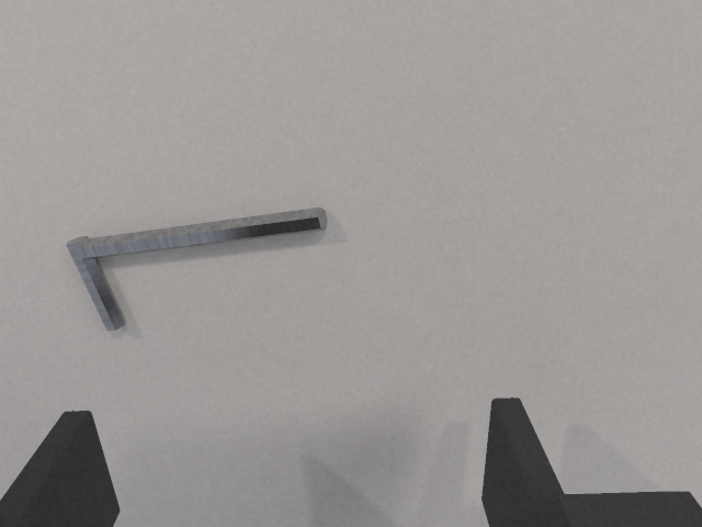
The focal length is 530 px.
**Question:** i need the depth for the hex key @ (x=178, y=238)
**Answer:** Roughly 9.4 cm.

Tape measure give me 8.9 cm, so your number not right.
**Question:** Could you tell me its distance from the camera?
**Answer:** 8.9 cm.

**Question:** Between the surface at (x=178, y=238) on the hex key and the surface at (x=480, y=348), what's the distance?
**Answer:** Roughly 5.5 cm.

